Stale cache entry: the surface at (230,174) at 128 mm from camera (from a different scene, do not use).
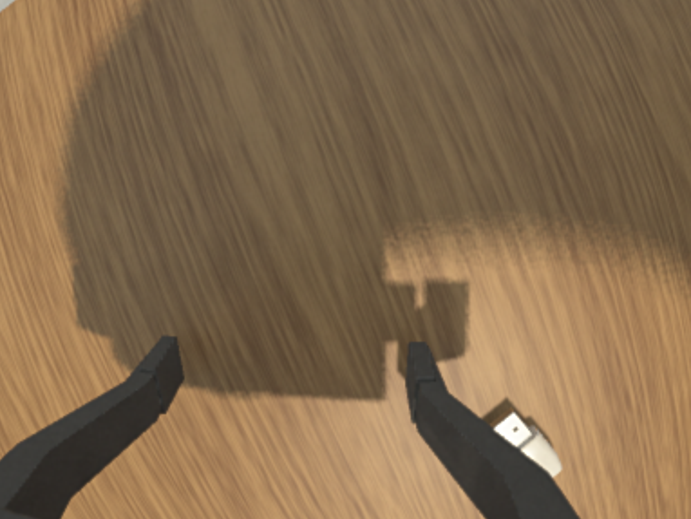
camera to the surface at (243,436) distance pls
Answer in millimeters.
about 155 mm

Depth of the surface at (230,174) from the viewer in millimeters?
about 147 mm

